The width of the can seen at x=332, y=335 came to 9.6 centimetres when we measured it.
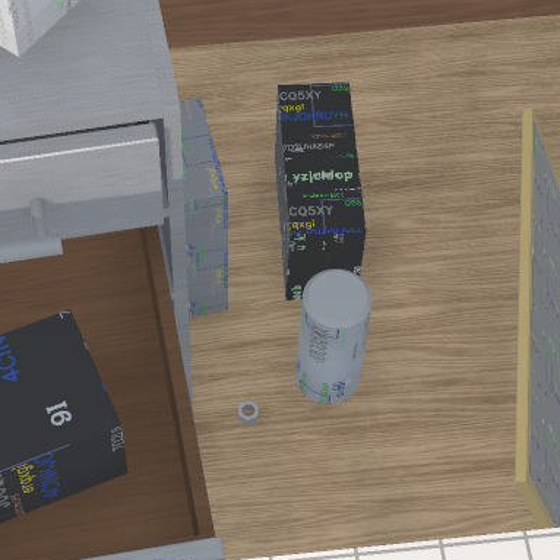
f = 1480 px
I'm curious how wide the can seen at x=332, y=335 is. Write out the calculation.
Actual size ≈ 9.6 cm, as given
No estimate is needed, so the answer is 9.6 cm.
